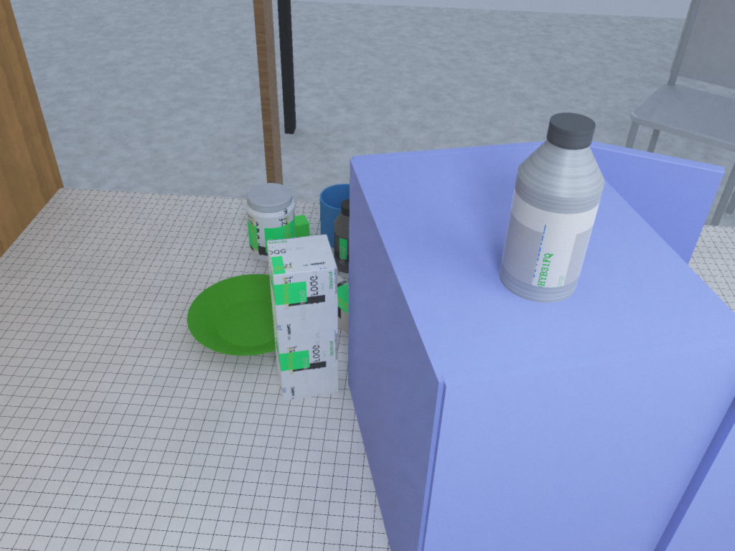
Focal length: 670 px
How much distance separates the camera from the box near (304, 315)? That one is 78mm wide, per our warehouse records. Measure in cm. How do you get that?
True size = 7.8 cm (your figure)
Edge pixels: (274, 320), (336, 315)
Apparent size = √((336 - 274)² + (320 - 315)²) = 62 px
Distance = focal length · true size / apparent size = 670 · 7.8 / 62 = 84.3 cm
